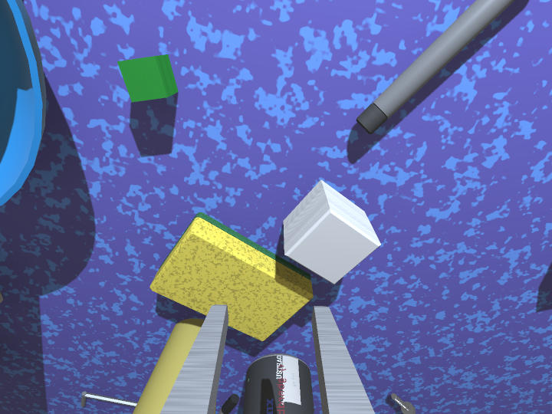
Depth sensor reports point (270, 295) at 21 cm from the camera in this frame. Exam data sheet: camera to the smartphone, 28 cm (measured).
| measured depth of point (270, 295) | 21 cm |
